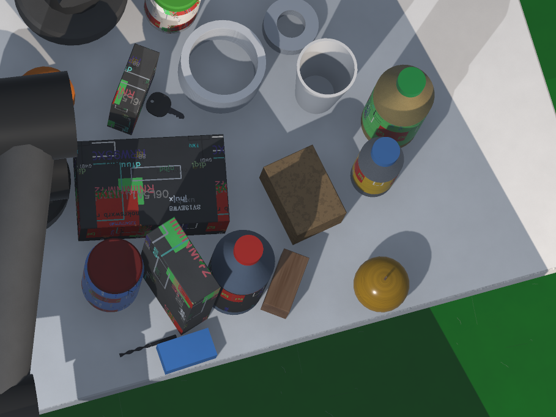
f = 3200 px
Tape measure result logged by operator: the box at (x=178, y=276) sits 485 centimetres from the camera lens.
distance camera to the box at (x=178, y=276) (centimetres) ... 485
